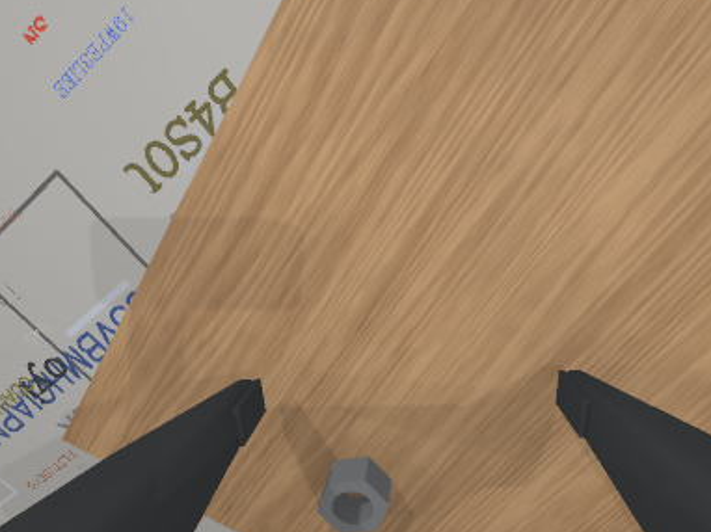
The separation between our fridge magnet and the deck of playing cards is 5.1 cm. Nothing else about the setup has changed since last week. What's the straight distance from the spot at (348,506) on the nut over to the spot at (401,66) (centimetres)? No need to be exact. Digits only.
17

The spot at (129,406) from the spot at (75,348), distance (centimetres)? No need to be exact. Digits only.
3

